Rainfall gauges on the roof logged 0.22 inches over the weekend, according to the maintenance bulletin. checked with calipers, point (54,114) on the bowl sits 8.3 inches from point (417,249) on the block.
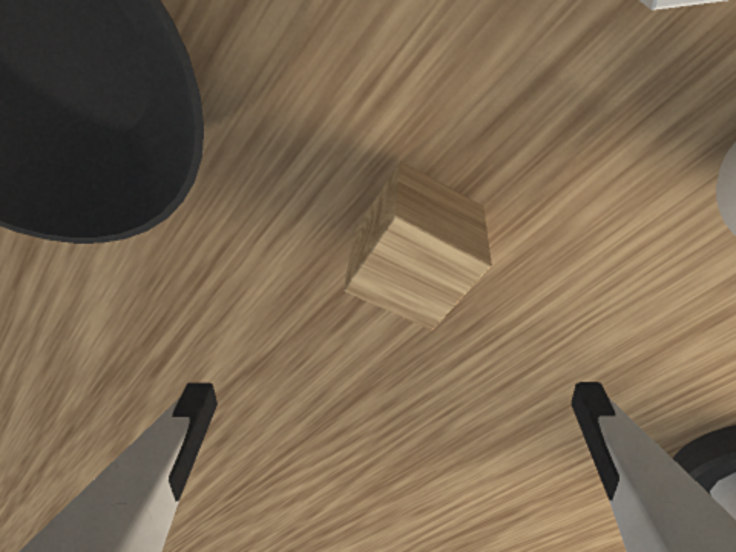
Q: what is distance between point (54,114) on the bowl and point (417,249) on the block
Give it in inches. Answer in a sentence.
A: The direct distance between point (54,114) on the bowl and point (417,249) on the block works out to 8.3 inches.
